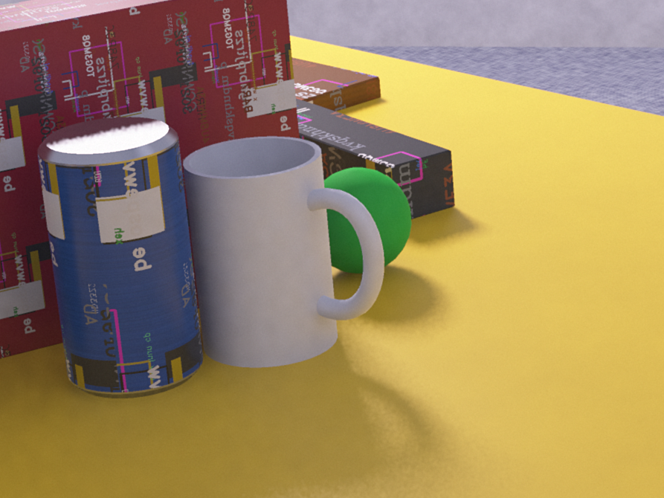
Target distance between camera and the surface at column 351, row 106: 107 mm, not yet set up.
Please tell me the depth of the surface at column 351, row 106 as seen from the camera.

1440 mm

